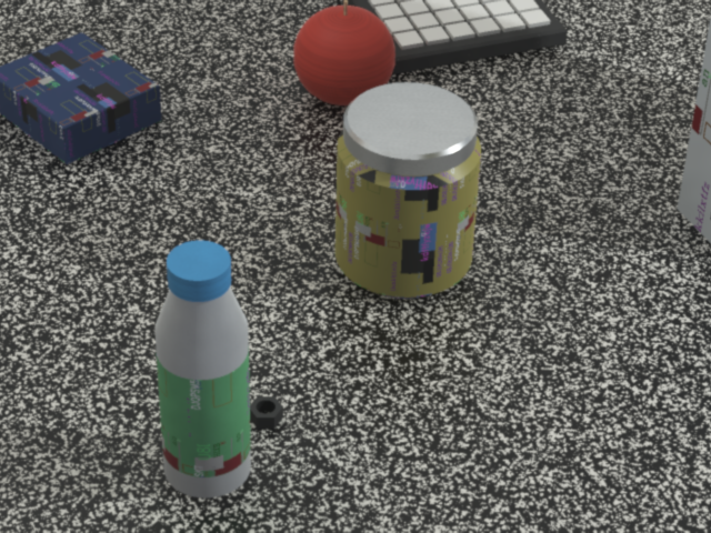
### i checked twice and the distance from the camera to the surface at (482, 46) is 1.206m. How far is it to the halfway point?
0.603m.

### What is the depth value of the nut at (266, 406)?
Around 0.938m.

